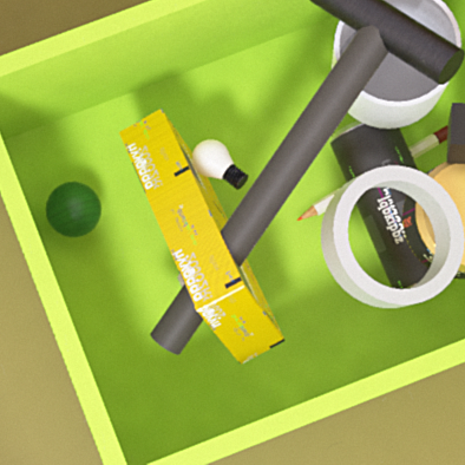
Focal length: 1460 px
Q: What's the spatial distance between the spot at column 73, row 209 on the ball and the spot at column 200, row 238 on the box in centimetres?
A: 13.3 cm.
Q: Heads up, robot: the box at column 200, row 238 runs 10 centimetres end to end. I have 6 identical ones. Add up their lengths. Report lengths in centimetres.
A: 60 cm.
